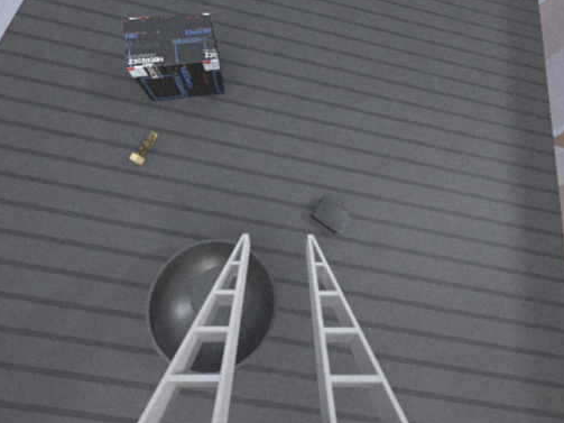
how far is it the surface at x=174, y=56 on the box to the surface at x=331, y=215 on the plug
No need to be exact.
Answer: My estimate is 25 cm.
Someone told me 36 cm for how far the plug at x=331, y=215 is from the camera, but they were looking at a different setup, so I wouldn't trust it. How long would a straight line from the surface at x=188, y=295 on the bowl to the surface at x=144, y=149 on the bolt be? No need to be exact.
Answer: Close to 17 cm.
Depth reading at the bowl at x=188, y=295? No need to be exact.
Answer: Its depth is about 22 cm.
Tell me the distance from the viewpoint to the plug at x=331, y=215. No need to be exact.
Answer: Depth: 24 cm.
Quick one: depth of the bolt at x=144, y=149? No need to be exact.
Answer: I'd estimate 24 cm.
